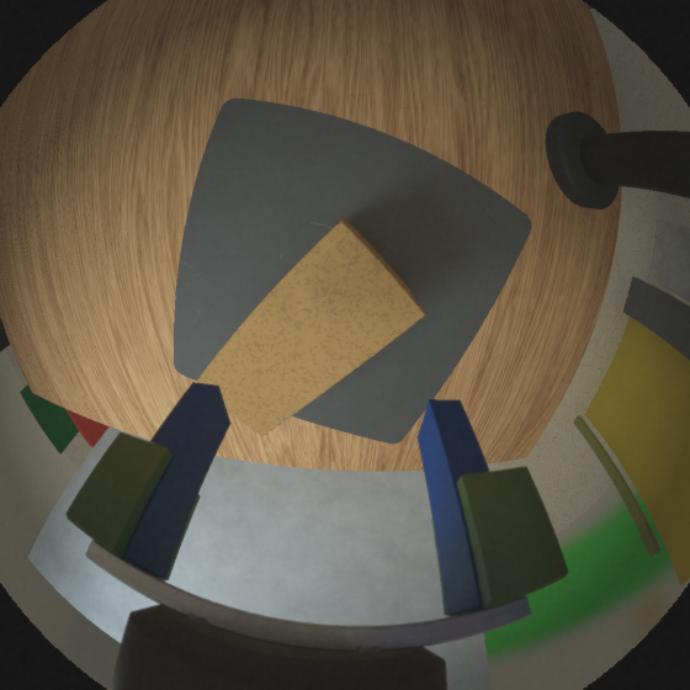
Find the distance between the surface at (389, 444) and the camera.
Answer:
28 cm.
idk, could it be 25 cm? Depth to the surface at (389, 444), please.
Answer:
28 cm.
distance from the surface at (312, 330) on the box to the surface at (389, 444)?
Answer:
19 cm.
